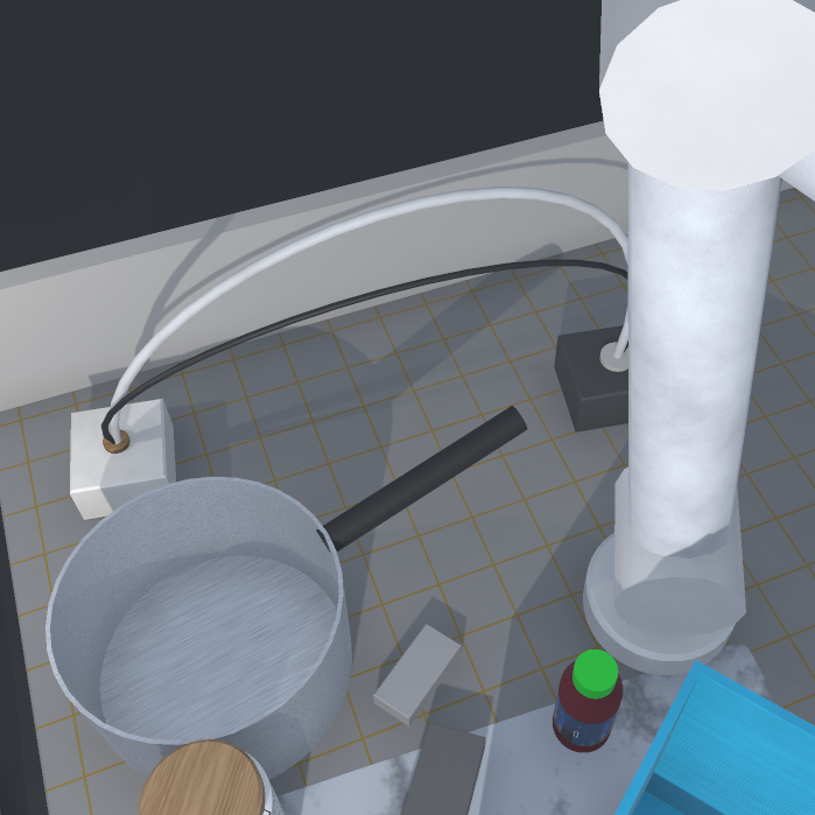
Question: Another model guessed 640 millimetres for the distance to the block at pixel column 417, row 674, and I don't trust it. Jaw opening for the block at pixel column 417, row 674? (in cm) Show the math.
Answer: Depth ≈ 79.0 cm
Endpoints: (398, 660), (436, 687)
Size in the image = √((436 − 398)² + (687 − 660)²) = 47 px
Focal length ≈ 1050 px
True size = depth × size in the image ÷ focal length = 79.0 × 47 ÷ 1050 = 3.5 cm
